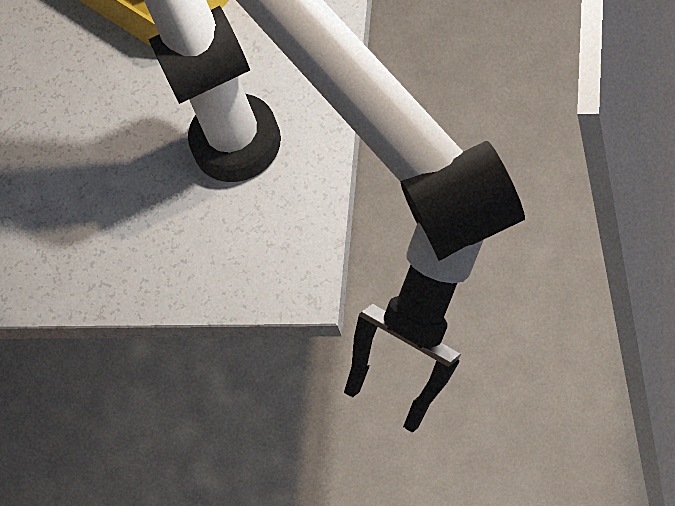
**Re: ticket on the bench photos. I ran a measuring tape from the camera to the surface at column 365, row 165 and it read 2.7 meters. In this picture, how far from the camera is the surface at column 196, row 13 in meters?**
1.9 meters.

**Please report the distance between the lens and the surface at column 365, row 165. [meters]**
2.7 meters.

